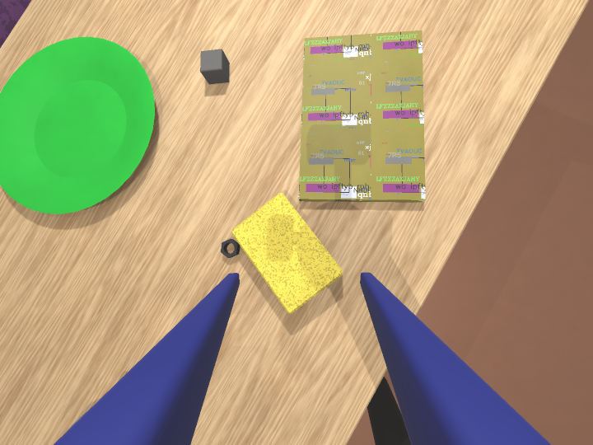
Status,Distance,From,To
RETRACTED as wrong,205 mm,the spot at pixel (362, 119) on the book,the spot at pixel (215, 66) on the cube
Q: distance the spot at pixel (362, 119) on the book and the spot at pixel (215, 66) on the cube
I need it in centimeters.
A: 18.8
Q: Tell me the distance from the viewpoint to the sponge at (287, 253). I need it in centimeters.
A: 30.1
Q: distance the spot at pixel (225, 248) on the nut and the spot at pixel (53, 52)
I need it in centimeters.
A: 36.6
